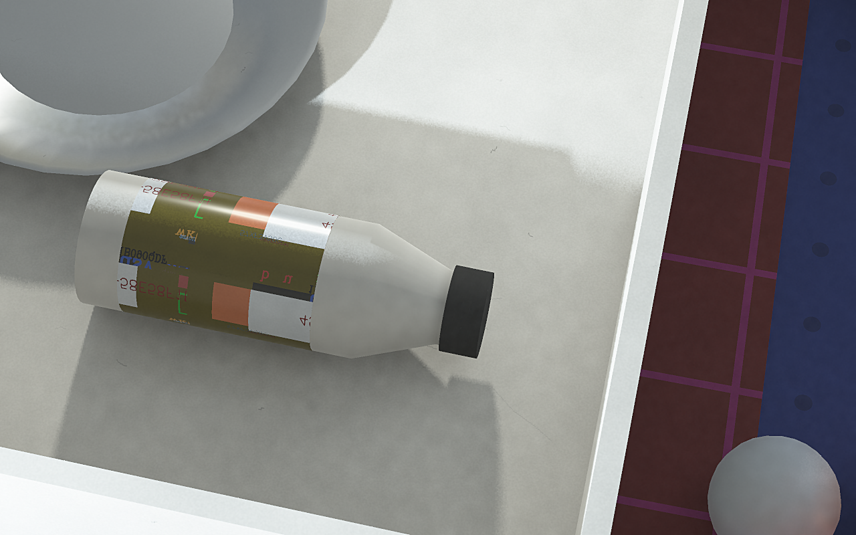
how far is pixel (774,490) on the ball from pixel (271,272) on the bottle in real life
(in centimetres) 17.8
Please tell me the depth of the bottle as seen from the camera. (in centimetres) 63.1
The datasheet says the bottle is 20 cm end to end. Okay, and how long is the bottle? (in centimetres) 20
